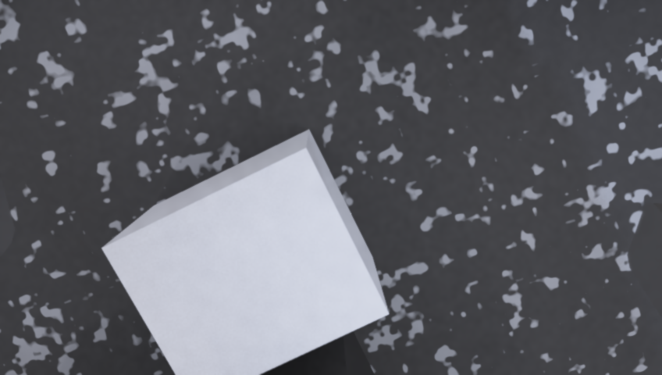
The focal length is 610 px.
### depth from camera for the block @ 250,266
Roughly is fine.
5 in

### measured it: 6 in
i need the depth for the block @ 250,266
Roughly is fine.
6 in

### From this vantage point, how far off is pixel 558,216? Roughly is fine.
8 in

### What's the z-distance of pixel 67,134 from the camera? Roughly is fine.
8 in

